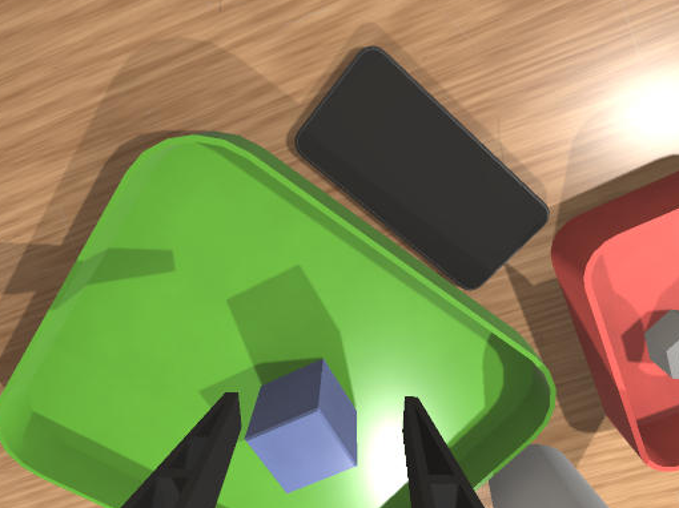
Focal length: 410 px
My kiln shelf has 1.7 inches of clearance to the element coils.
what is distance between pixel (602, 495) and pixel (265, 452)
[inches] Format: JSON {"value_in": 10.8}
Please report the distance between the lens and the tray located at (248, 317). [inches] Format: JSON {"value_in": 10.5}
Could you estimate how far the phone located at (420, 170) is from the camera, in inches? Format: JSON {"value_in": 8.9}
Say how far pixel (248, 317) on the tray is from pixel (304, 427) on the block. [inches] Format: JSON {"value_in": 3}
